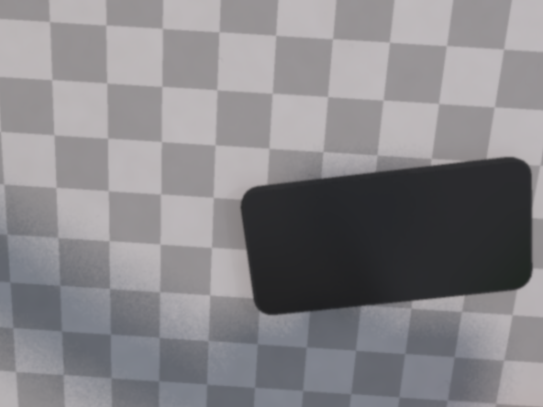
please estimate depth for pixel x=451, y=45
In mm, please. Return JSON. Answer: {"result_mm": 261}
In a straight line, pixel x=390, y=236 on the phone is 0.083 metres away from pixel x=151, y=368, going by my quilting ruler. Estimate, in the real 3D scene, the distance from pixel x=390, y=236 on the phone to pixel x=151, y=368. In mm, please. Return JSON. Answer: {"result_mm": 83}
